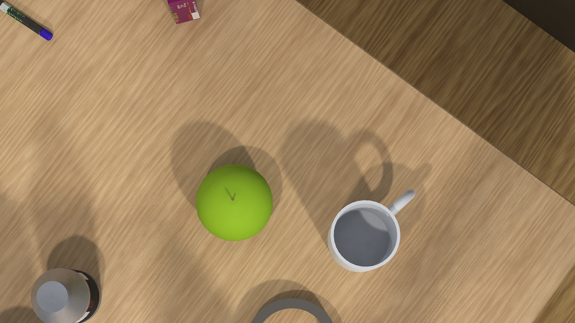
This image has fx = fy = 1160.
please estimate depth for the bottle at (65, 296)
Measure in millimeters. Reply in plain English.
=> Approximately 1104 millimetres.
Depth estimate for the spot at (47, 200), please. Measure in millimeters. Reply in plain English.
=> Roughly 1232 millimetres.
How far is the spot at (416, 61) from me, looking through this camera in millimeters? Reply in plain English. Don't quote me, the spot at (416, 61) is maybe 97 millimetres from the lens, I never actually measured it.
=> Depth: 1908 millimetres.
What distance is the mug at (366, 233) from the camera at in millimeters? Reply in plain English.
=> About 1224 millimetres from the camera.
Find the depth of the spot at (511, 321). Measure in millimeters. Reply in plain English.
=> Close to 1217 millimetres.
